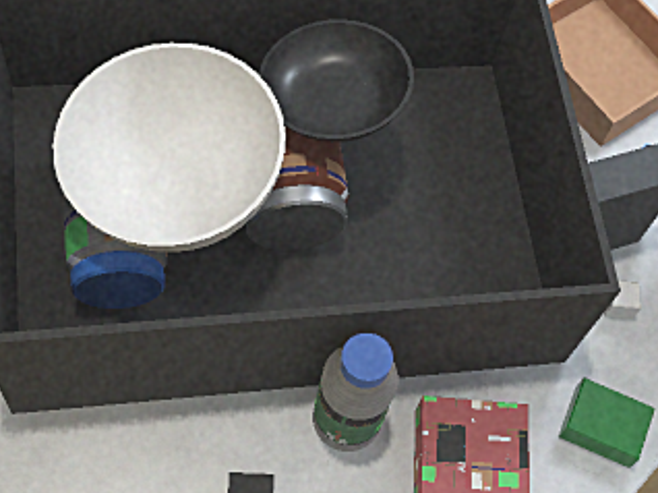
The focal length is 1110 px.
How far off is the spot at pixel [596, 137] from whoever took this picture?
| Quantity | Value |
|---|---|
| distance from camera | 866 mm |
866 mm
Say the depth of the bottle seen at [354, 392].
656 mm
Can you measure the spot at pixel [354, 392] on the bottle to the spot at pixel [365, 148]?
247 mm
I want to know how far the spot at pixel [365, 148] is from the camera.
844 mm
